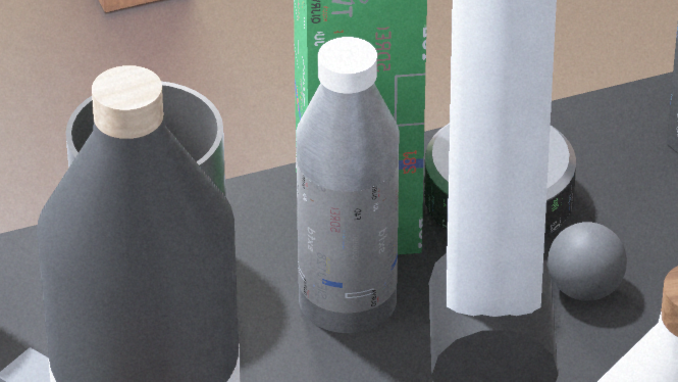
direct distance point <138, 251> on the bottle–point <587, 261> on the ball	38 cm.
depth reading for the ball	153 cm.
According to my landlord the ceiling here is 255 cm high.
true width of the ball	4 cm.
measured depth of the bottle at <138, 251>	123 cm.
